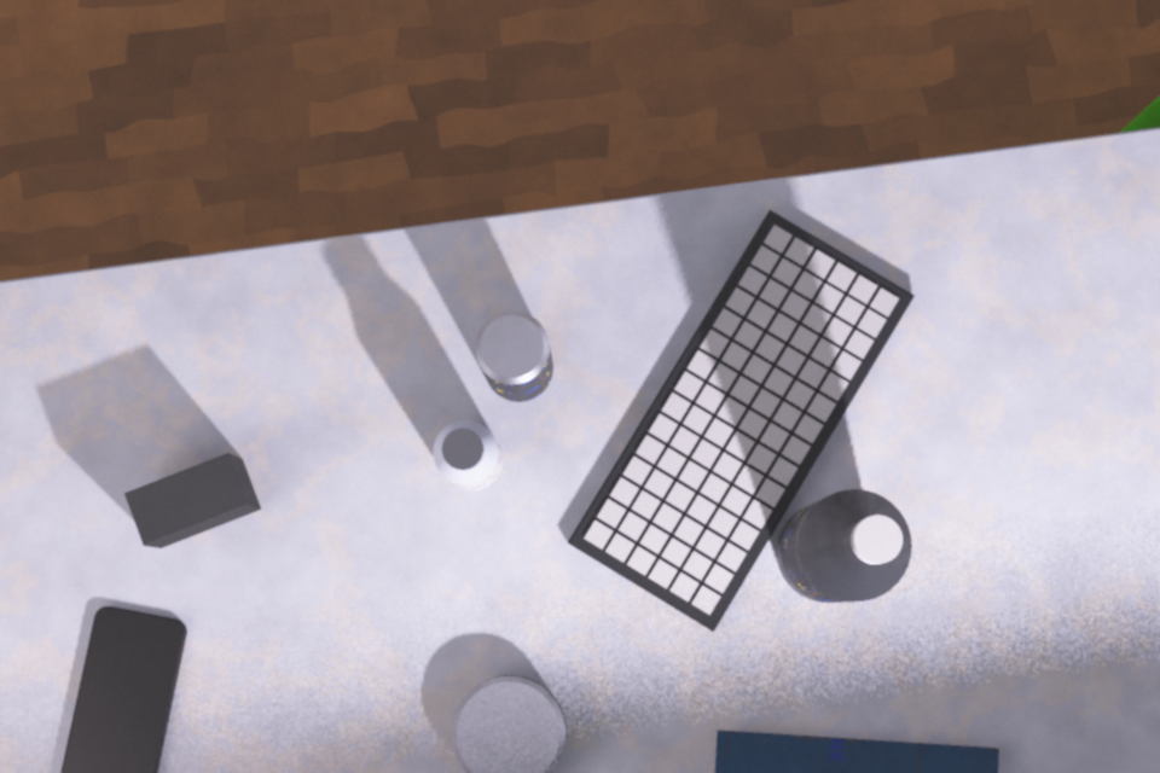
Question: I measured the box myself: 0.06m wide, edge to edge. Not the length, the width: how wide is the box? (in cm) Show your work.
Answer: True size: about 6.0 cm (given)
No estimate is needed, so the answer is 6.0 cm.
